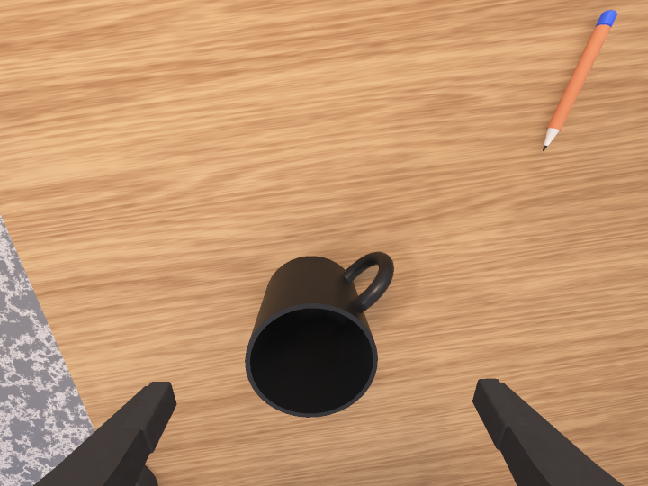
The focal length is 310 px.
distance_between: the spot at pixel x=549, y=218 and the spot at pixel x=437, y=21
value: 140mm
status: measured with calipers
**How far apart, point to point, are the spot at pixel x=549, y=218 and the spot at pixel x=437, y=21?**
It comes to 140mm.

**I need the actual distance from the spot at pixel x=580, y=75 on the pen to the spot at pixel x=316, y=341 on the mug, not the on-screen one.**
I get 224mm.

